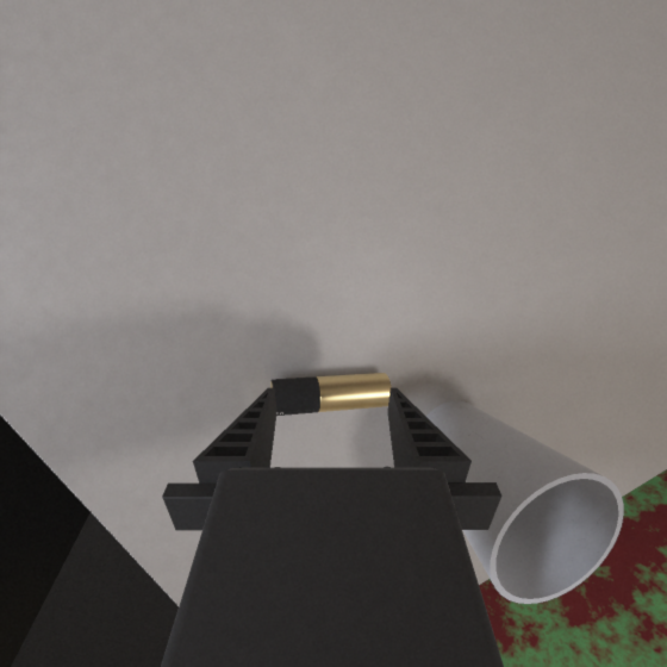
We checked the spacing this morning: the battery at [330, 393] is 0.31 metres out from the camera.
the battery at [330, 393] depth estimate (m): 0.31
